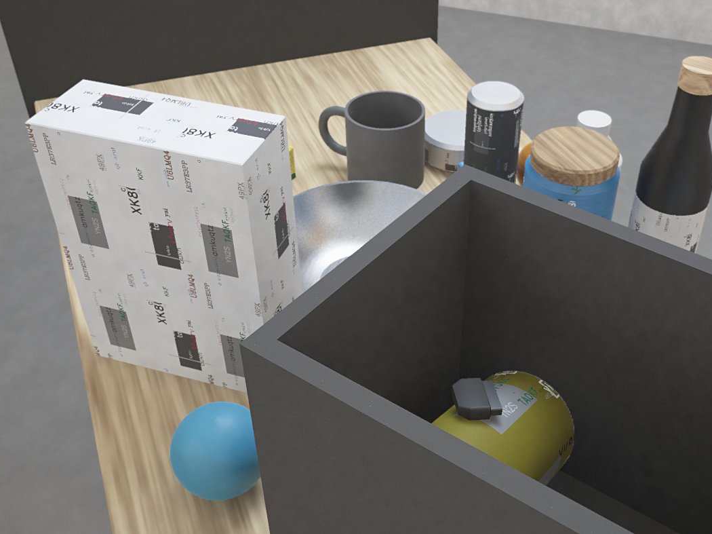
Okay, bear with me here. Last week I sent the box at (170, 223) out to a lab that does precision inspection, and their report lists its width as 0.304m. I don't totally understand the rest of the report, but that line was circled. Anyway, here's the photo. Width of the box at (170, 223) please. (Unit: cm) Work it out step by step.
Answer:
Real span: about 30.4 cm (from the question)
Answer: 30.4 cm
